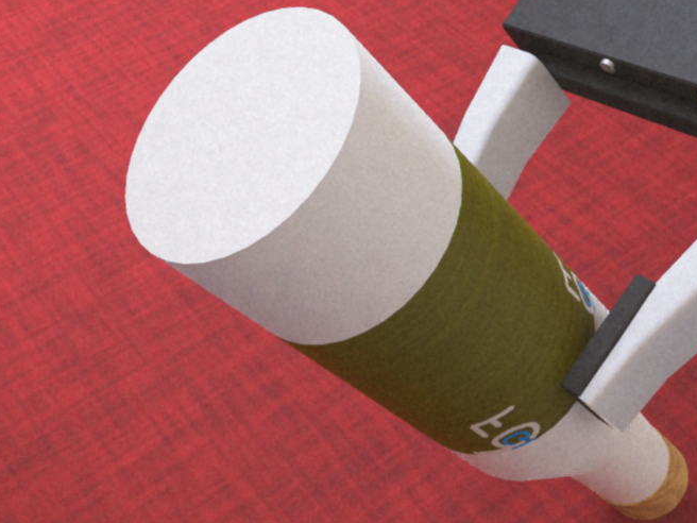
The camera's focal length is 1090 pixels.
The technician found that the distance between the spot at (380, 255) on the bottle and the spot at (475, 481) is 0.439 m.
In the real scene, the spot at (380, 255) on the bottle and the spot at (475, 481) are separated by 0.439 m, point to point.
